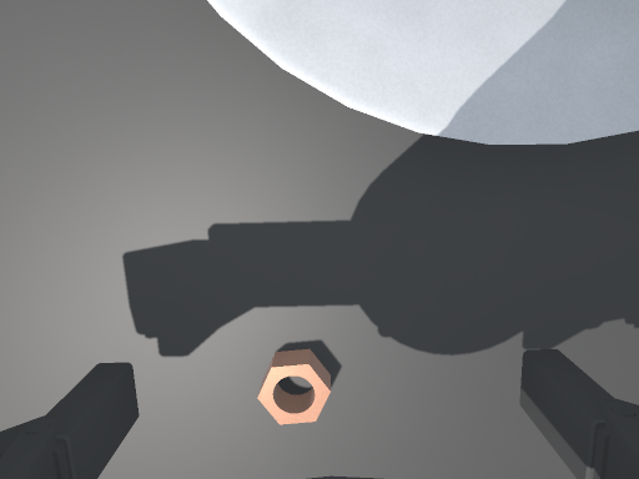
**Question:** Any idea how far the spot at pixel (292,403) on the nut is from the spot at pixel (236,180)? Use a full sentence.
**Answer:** Between the spot at pixel (292,403) on the nut and the spot at pixel (236,180), the distance is 2.8 inches.

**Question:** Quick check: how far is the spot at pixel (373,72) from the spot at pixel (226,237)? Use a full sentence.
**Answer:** The Euclidean distance from the spot at pixel (373,72) to the spot at pixel (226,237) measures 2.5 inches.

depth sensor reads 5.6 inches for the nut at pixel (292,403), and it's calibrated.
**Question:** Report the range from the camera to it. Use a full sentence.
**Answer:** The nut at pixel (292,403) is at a depth of 5.6 inches.

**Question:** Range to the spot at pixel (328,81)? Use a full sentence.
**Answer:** Seen from the camera, the spot at pixel (328,81) lies at a depth of 4.3 inches.

